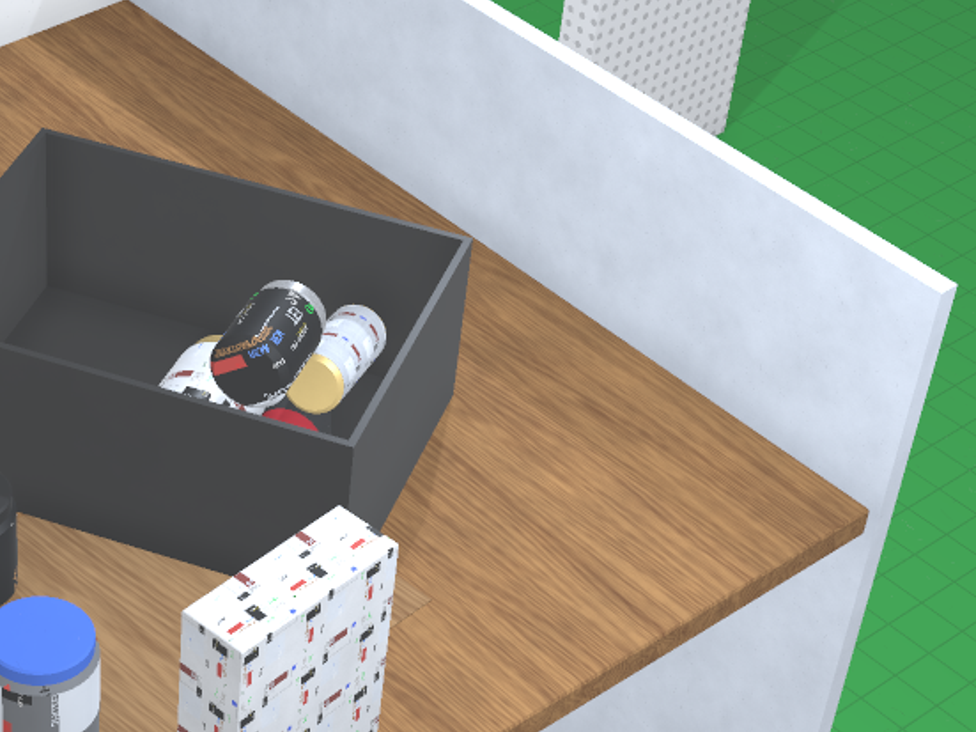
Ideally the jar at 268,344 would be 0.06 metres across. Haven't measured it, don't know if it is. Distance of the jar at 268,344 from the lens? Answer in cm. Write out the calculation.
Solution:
Physical size ≈ 6.6 cm
Opposite edges: (234, 320), (303, 366)
Size in pixels = √((303 - 234)² + (366 - 320)²) = 83 px
Focal length ≈ 2550 px
Depth = focal length × physical size / size in pixels = 2550 × 6.6 / 83 = 202.8 cm
